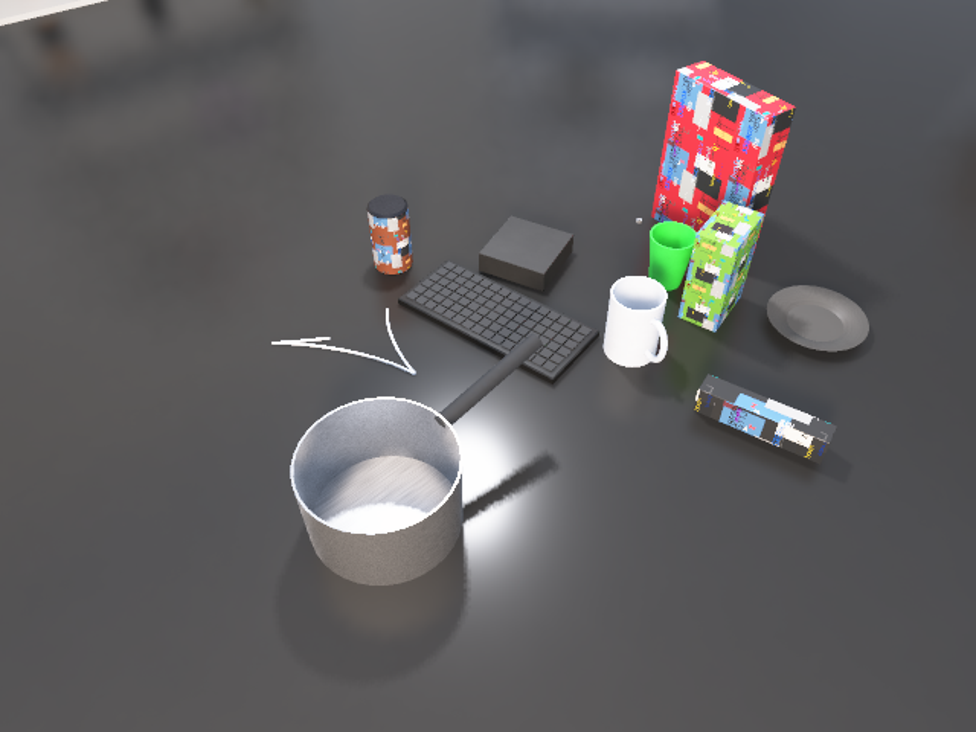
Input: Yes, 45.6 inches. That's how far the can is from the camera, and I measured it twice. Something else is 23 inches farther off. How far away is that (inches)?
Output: 68.6 inches
